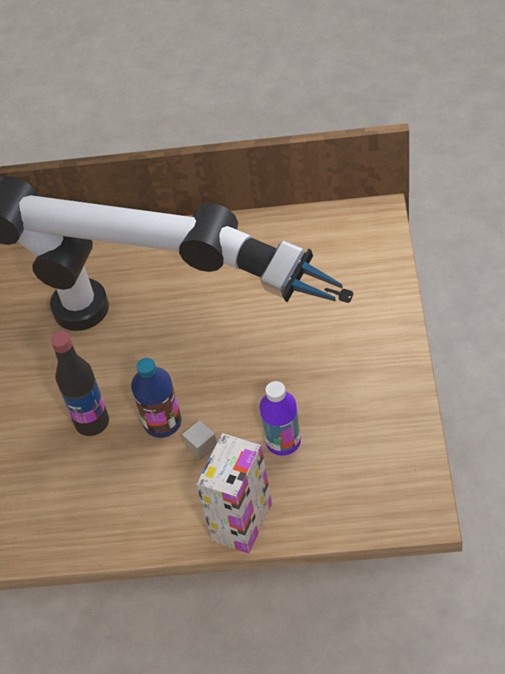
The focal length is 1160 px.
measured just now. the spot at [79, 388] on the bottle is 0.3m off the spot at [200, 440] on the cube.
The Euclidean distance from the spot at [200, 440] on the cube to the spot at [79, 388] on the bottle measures 0.3m.
